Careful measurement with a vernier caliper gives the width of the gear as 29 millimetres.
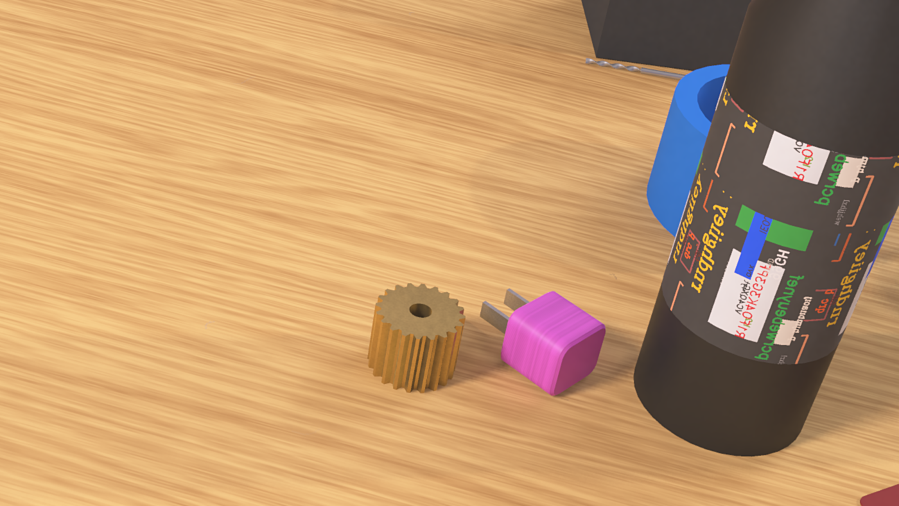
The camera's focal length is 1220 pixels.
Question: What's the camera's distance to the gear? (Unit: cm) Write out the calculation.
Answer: Real span = 2.9 cm (your figure)
Endpoints: (372, 329), (459, 347)
Span in the image = √((459 - 372)² + (347 - 329)²) = 89 px
Depth = focal length · real span / span in the image = 1220 · 2.9 / 89 = 39.8 cm
